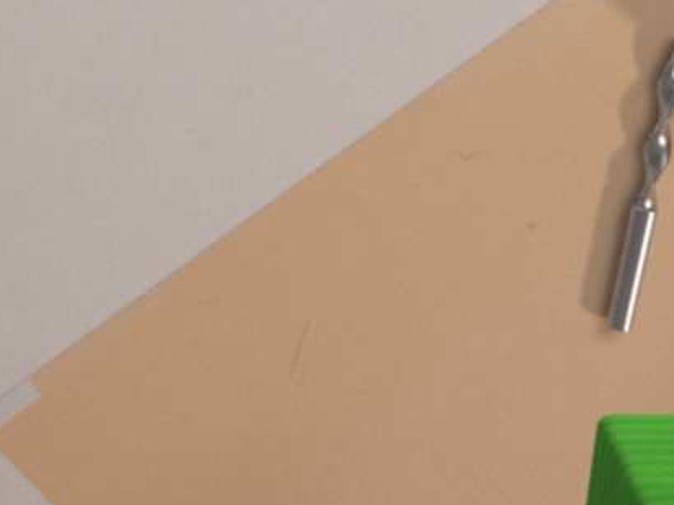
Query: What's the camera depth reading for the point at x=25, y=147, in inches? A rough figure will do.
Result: 9 inches
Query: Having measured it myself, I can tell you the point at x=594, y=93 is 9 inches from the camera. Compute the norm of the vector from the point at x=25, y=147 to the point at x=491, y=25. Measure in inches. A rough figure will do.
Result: 4 inches
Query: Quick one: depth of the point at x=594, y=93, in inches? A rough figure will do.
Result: 9 inches
